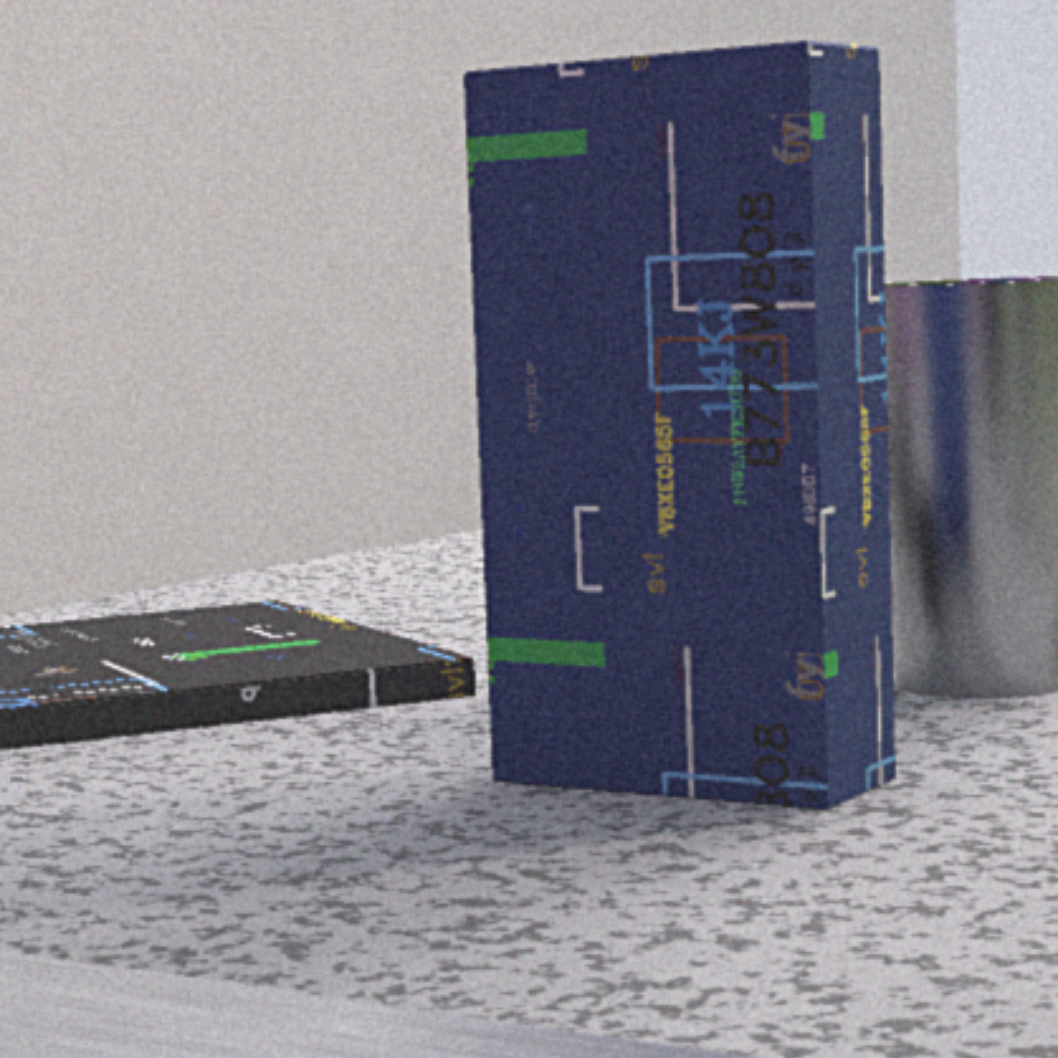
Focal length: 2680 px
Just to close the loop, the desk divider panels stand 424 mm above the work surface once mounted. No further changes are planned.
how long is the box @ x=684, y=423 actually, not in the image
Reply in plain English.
It comes to about 170 mm.

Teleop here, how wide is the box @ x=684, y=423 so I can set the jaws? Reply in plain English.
96 mm

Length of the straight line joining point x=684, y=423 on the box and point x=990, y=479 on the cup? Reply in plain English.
Looks like 149 mm.

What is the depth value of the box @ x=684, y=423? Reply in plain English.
Somewhere near 611 mm.

